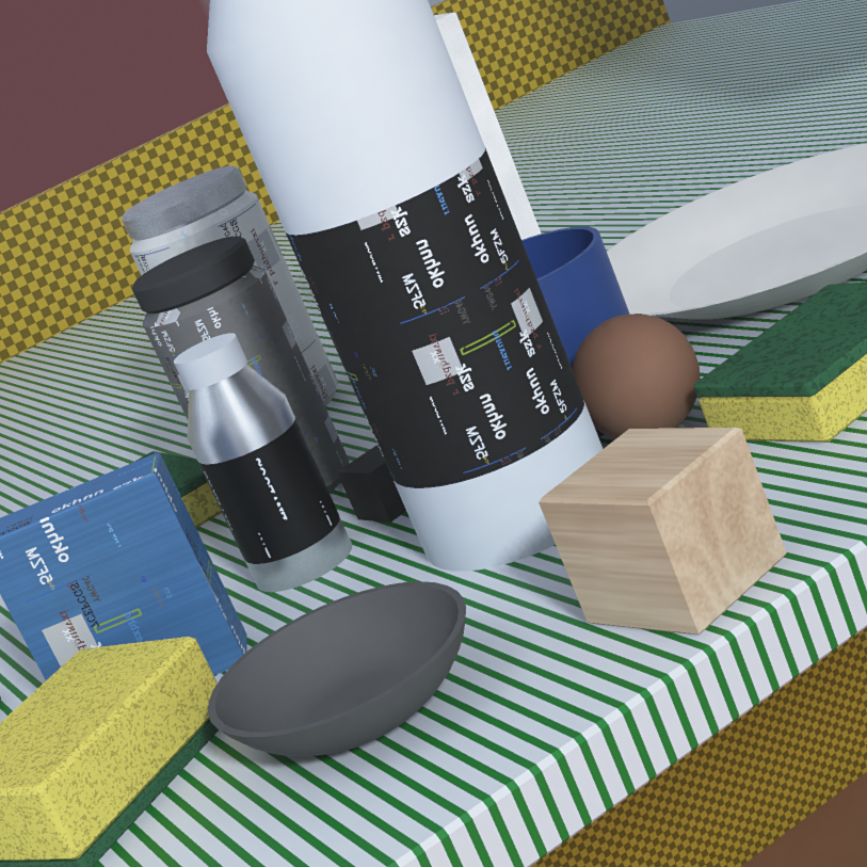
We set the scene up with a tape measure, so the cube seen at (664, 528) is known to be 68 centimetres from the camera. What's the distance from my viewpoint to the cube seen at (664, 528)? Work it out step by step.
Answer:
Depth ≈ 68.0 cm, as given
No estimate is needed, so the answer is 68.0 cm.
